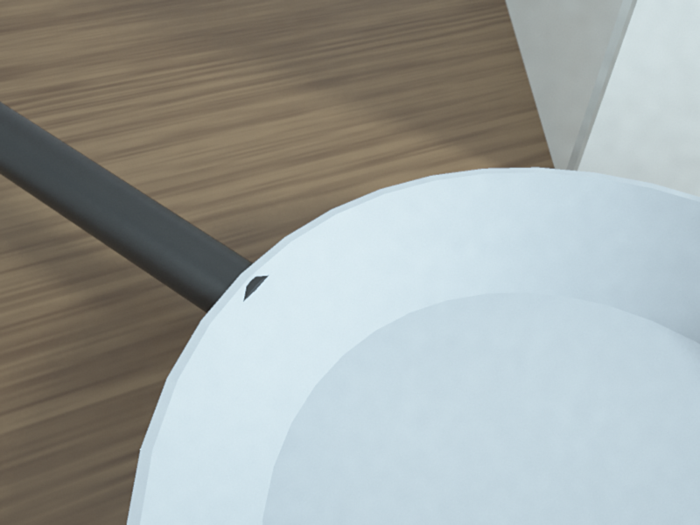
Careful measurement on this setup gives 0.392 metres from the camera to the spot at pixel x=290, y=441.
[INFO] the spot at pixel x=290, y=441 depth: 0.392 metres
